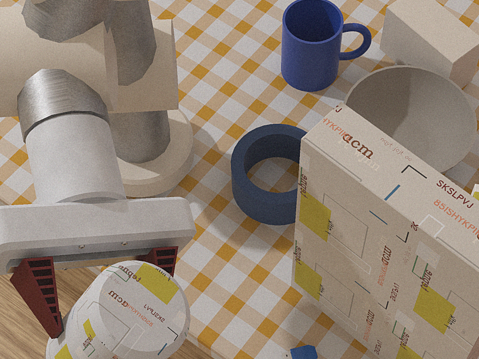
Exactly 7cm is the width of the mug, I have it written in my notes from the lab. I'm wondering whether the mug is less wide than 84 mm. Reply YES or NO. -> YES
